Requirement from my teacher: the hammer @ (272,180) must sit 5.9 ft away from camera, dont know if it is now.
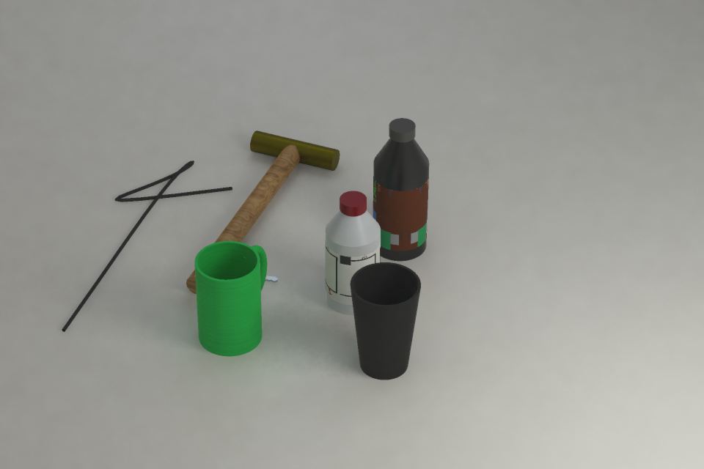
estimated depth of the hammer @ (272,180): 8.2 ft
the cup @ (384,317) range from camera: 7.1 ft
